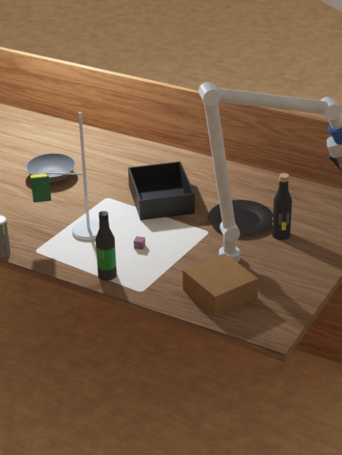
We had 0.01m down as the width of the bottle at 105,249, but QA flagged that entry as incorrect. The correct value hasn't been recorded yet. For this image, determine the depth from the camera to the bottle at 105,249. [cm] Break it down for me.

Actual size ≈ 5.9 cm
Edges: (95, 246), (114, 245)
Size in the image = √((114 - 95)² + (246 - 245)²) = 19 px
Focal length ≈ 1000 px
Distance = focal length × actual size / size in the image = 1000 × 5.9 / 19 = 310.5 cm
